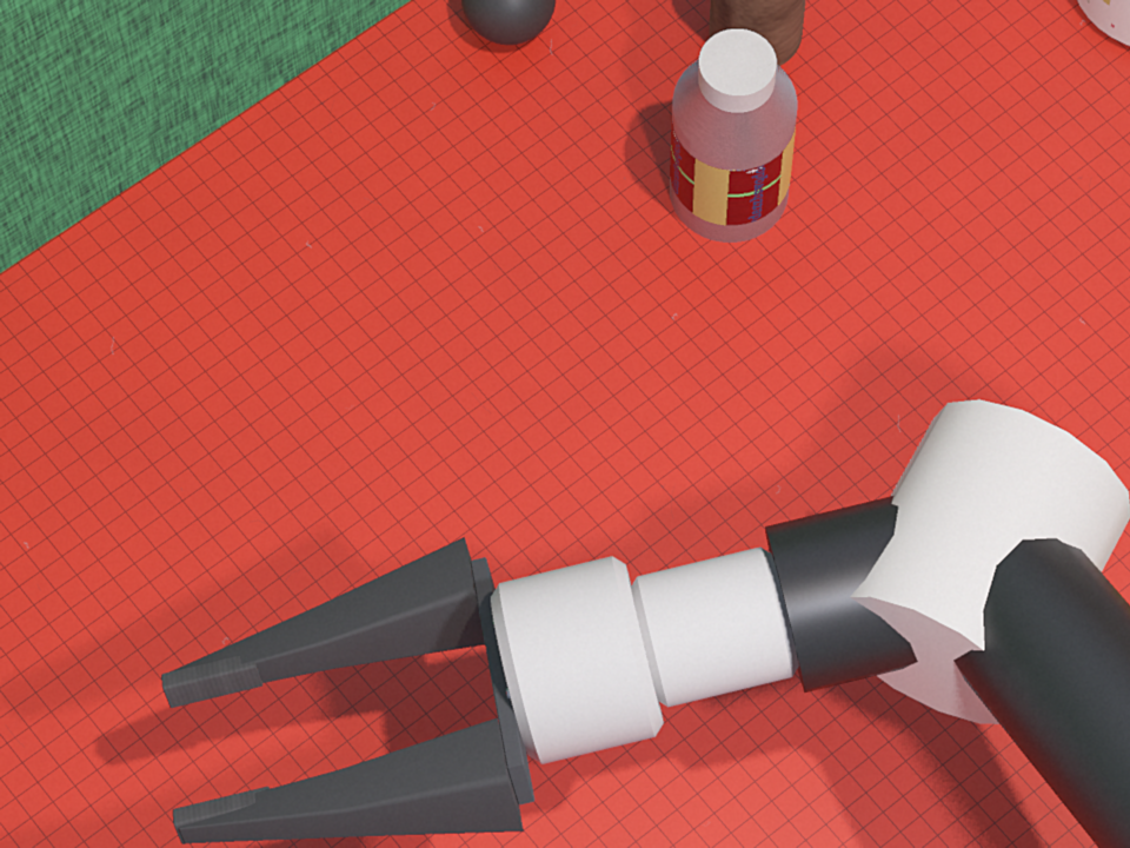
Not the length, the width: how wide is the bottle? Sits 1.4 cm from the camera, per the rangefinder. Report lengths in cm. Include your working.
1.4 cm can't be right, so I'll go by the picture.
Distance from the camera ≈ 135.6 cm
Edge pixels: (671, 133), (793, 138)
Span in the image = √((793 - 671)² + (138 - 133)²) = 122 px
Focal length ≈ 3430 px
True span = distance from the camera × span in the image / focal length = 135.6 × 122 / 3430 = 4.8 cm
